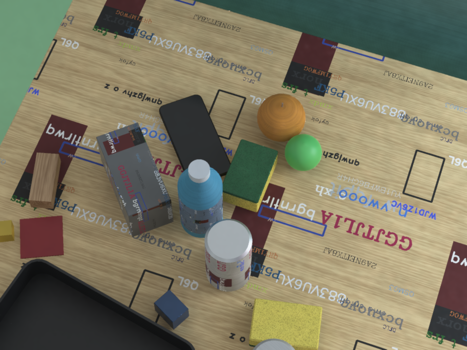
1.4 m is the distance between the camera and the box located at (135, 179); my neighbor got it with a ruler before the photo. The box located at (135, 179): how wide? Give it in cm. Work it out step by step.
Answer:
Distance from the camera = 140.0 cm, as given
Opposite edges: (113, 188), (157, 170)
Span in the image = √((157 − 113)² + (188 − 170)²) = 48 px
Focal length ≈ 1130 px
Physical span = distance from the camera × span in the image ÷ focal length = 140.0 × 48 ÷ 1130 = 5.9 cm
